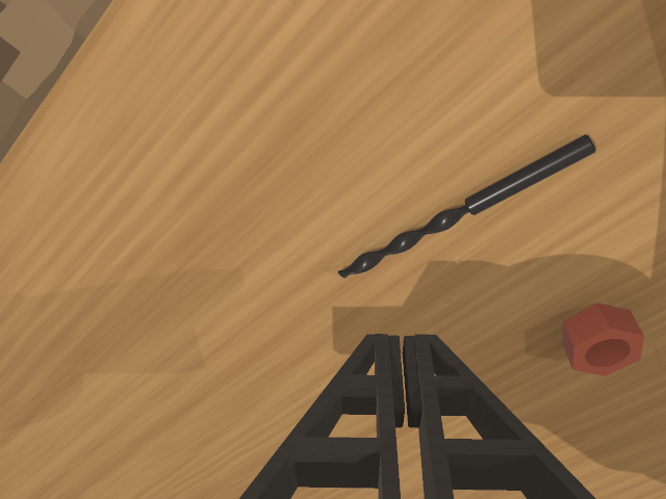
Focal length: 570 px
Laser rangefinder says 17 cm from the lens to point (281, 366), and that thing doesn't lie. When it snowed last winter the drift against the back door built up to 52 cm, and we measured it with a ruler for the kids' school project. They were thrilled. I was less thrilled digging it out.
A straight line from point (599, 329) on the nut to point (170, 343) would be 12 cm long.
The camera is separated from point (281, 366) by 17 cm.
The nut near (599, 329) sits 15 cm from the camera.
